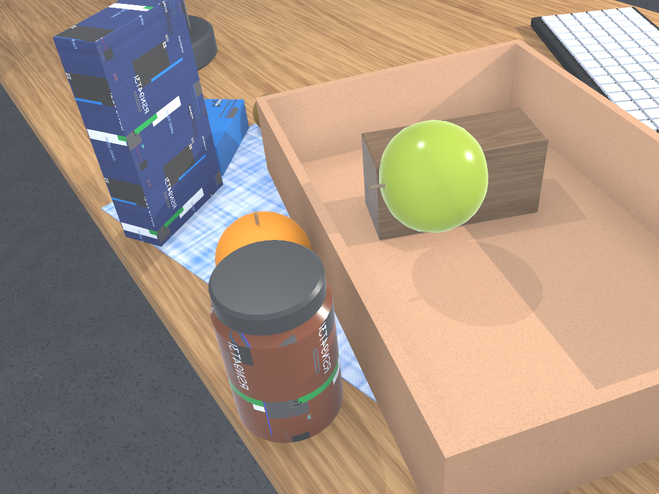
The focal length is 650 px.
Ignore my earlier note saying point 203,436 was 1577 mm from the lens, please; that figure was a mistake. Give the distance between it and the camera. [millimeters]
1325 mm.
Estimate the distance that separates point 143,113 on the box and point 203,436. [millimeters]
977 mm.
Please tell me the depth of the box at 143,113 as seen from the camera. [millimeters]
487 mm.
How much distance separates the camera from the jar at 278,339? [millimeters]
331 mm.
